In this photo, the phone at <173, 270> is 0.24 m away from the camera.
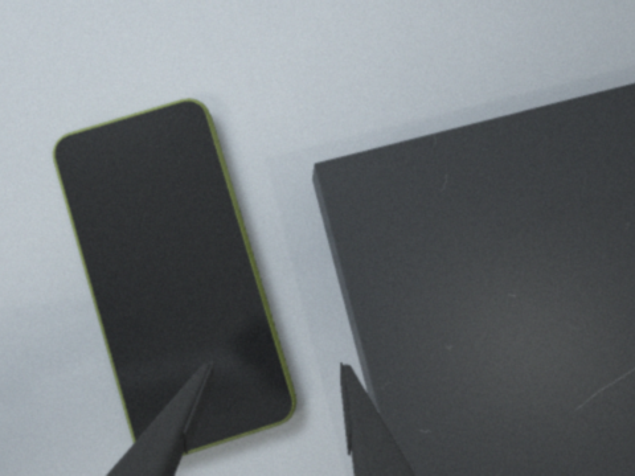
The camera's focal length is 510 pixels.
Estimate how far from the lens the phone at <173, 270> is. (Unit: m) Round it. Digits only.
0.24
